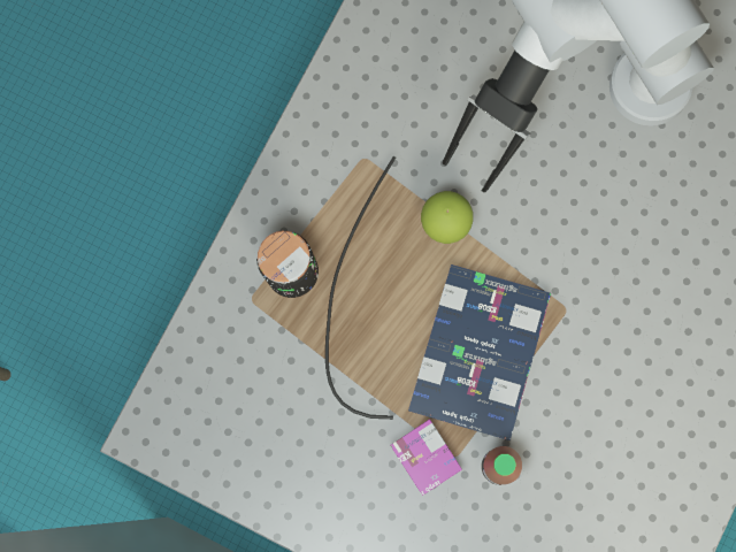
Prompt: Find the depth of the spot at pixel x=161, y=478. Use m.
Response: 1.92 m.

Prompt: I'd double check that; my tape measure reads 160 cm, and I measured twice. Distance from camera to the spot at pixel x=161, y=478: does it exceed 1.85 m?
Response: No.

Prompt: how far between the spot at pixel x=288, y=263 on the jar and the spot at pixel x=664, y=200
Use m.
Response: 0.5 m.

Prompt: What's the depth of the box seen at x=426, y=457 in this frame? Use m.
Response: 1.56 m.

